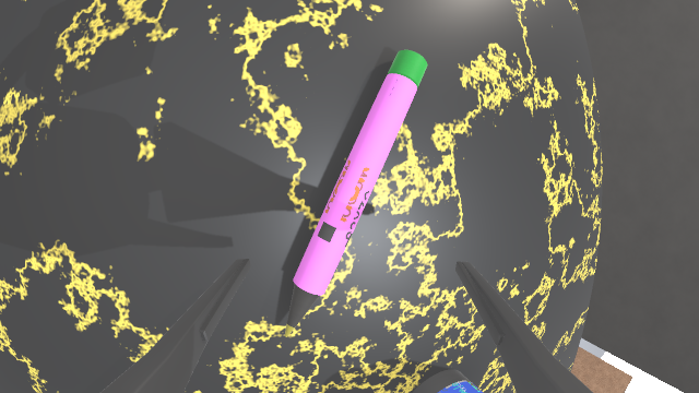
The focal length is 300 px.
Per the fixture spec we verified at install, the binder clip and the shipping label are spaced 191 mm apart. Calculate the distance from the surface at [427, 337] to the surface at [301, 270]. 103 mm
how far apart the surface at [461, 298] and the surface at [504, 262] 42 mm
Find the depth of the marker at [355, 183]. 120 mm
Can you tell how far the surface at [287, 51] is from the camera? 114 mm
